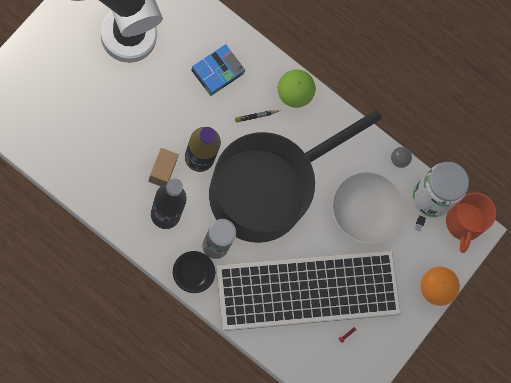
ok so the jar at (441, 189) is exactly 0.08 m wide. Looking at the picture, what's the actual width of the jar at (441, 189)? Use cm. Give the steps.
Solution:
Real size ~ 8.0 cm (from the question)
No estimate is needed, so the answer is 8.0 cm.
